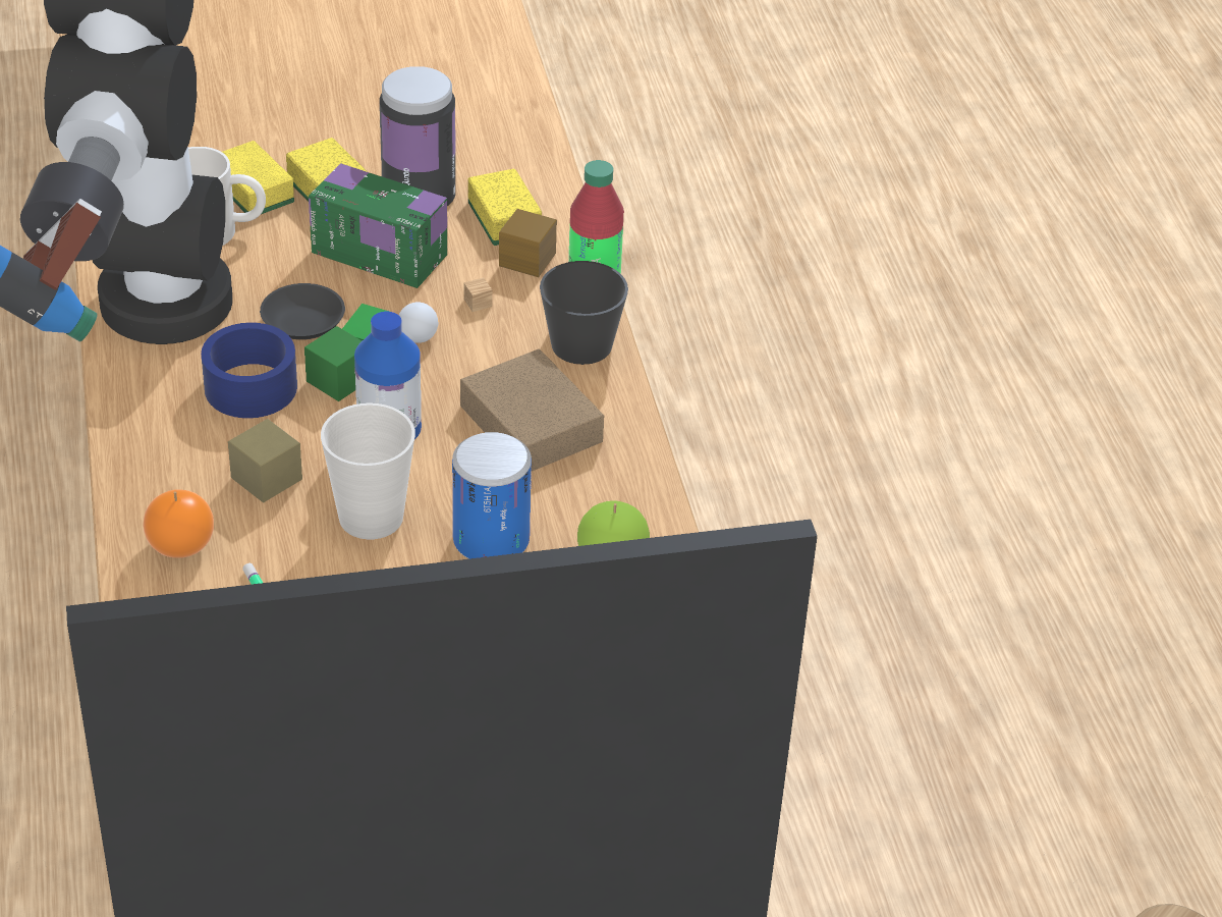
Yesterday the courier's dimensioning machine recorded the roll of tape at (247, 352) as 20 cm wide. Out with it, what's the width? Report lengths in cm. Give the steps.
Actual size ≈ 20.0 cm (your figure)
So the width is 20.0 cm.
